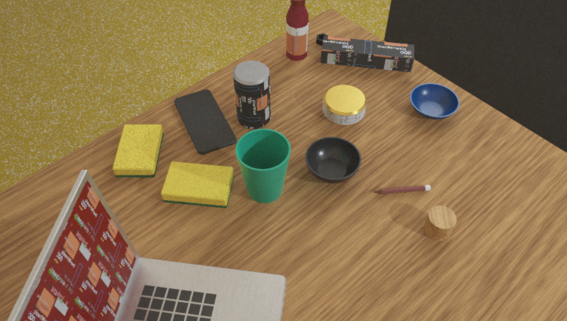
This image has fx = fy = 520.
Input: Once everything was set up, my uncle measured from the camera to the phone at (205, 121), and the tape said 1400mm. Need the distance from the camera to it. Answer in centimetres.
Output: 140
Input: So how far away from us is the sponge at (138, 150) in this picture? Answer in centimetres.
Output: 130.4
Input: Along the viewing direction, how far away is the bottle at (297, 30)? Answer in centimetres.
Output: 149.2
